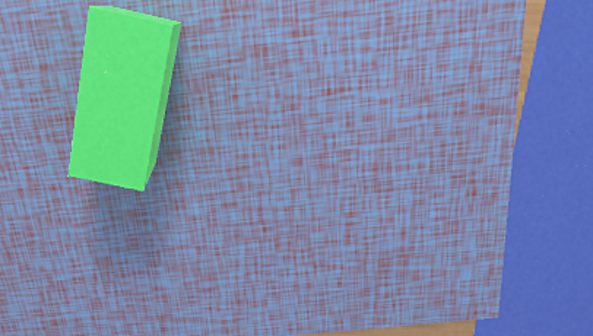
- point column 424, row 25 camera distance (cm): 32.3
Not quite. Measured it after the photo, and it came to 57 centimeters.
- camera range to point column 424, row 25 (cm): 57
